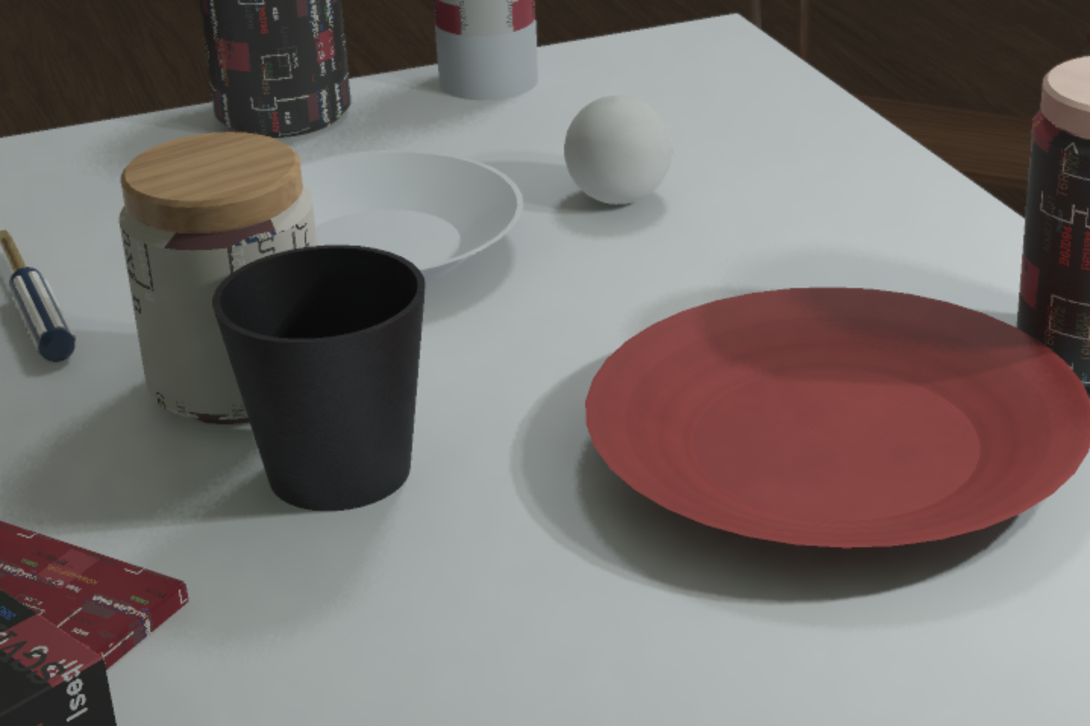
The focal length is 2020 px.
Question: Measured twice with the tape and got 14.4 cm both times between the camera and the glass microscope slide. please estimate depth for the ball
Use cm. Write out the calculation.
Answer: Actual size ~ 5.5 cm
Edges: (564, 150), (670, 150)
Apparent size = 670 - 564 = 106 px
Distance = focal length * actual size / apparent size = 2020 * 5.5 / 106 = 104.8 cm
